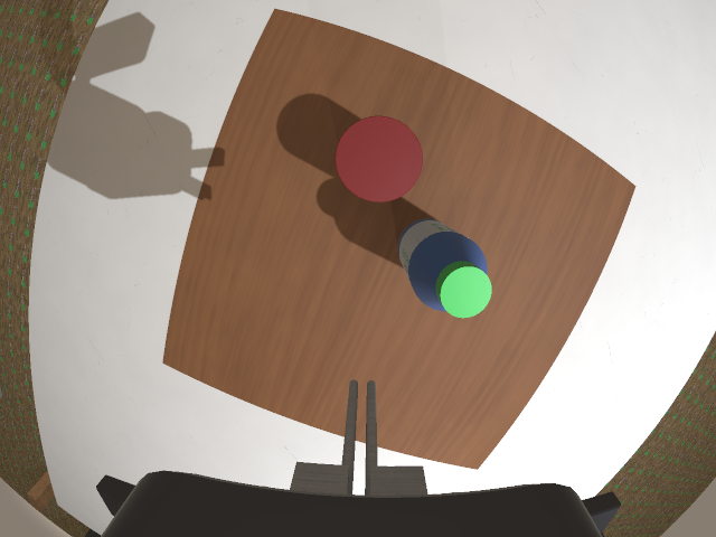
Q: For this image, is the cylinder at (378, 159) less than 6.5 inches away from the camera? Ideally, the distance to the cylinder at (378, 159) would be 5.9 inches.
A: No.
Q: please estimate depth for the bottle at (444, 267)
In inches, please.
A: About 7.8 inches.
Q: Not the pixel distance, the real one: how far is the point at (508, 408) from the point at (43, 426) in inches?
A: About 30.2 inches.
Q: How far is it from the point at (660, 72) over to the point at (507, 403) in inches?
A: About 17.3 inches.
